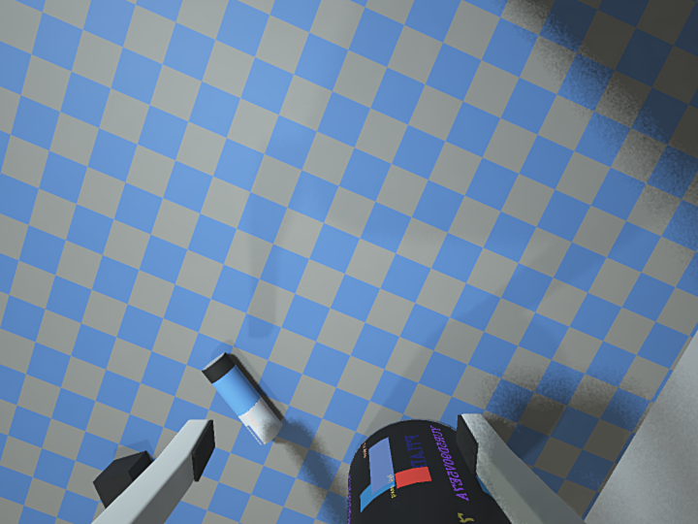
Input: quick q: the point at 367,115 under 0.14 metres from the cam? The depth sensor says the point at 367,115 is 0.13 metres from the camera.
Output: yes
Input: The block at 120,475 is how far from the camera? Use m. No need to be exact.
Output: ~0.14 metres
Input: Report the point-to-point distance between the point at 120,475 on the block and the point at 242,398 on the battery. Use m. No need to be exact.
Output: ~0.06 metres
